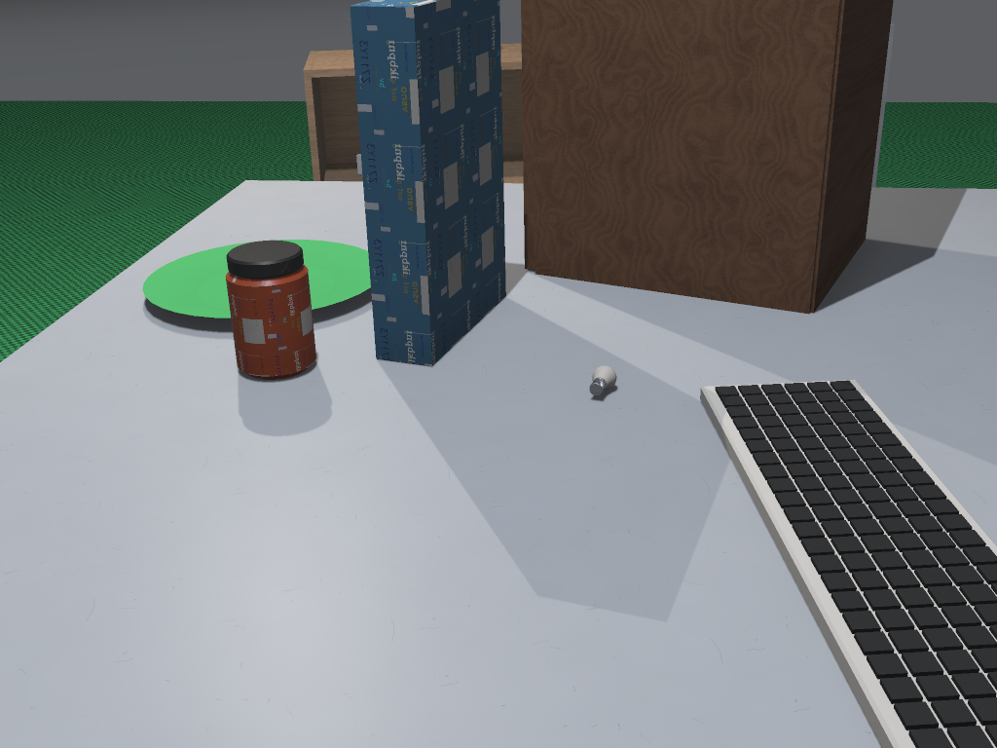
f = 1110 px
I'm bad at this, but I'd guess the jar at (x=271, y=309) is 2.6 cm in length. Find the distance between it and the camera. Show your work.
Actual size: about 12.2 cm
Edge pixels: (263, 240), (277, 379)
Apparent size = sqrt((277 - 263)^2 + (379 - 240)^2) = 140 px
Depth = focal length * actual size / apparent size = 1110 * 12.2 / 140 = 96.7 cm
